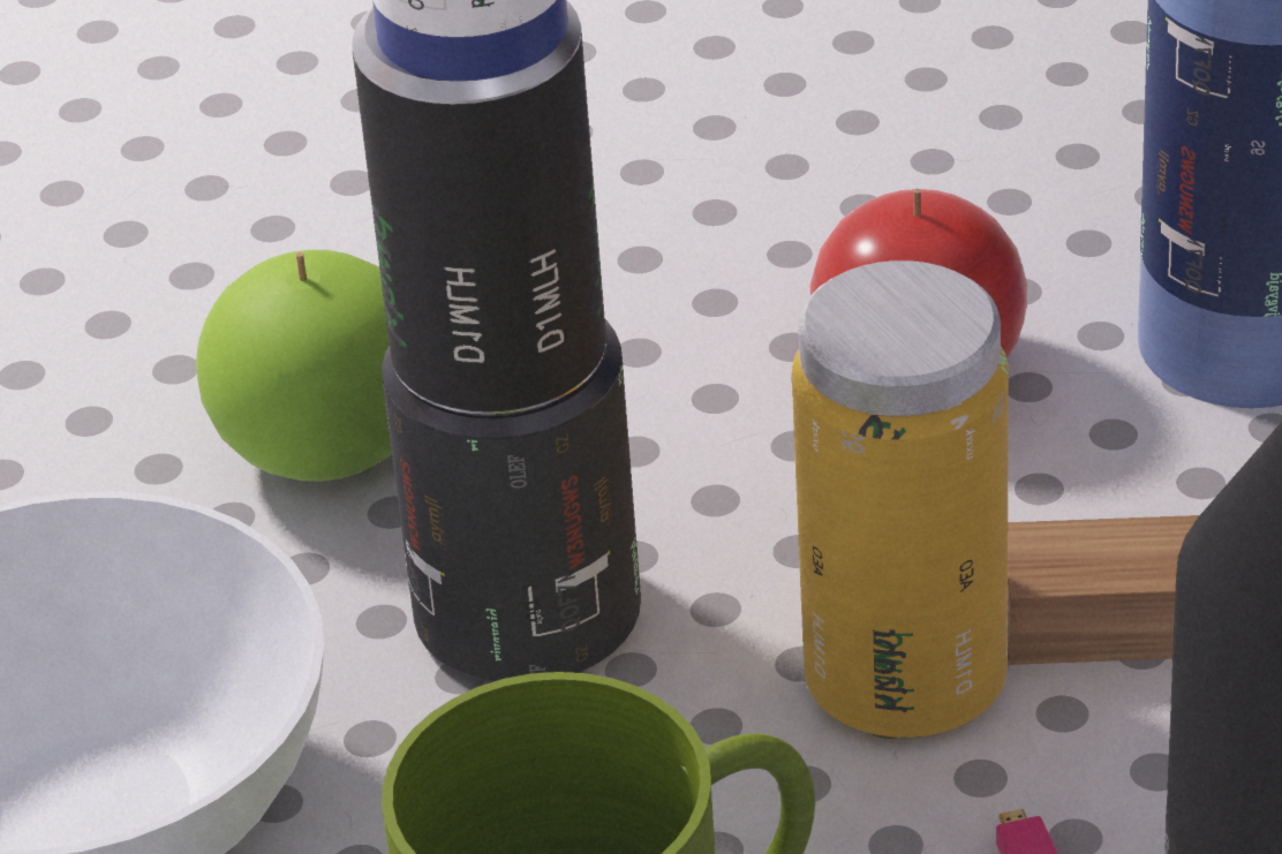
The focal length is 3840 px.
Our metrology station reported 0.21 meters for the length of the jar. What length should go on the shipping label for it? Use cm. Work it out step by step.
Real size = 21.0 cm (your figure)
No estimate is needed, so the answer is 21.0 cm.
